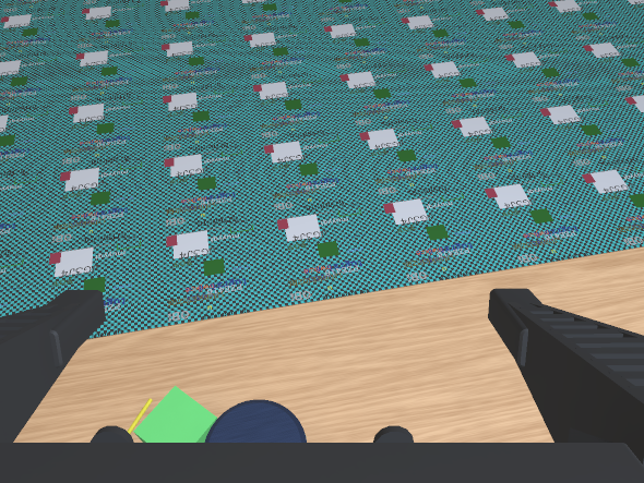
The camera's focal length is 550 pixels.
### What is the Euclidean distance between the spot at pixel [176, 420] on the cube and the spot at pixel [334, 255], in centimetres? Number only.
102

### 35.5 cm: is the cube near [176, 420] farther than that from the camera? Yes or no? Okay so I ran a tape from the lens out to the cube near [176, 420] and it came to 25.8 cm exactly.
no

